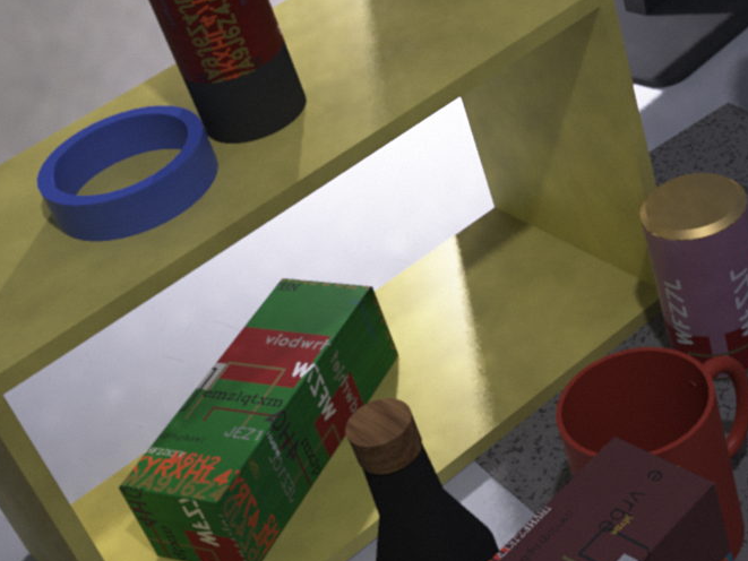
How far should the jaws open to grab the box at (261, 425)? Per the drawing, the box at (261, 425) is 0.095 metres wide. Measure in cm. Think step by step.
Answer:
True size: about 9.5 cm, as given
There's nothing to calculate: the width is 9.5 cm.
